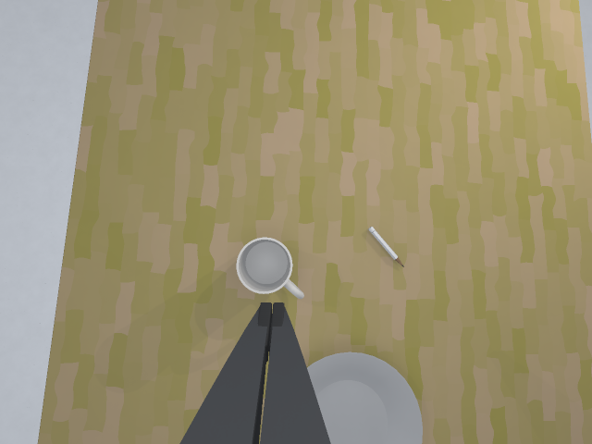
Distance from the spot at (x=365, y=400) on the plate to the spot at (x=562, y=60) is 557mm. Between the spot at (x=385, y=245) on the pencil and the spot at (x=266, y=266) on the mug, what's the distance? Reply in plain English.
A straight line from the spot at (x=385, y=245) on the pencil to the spot at (x=266, y=266) on the mug would be 152mm long.
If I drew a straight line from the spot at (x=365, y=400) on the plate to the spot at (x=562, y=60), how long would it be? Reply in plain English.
Between the spot at (x=365, y=400) on the plate and the spot at (x=562, y=60), the distance is 557mm.
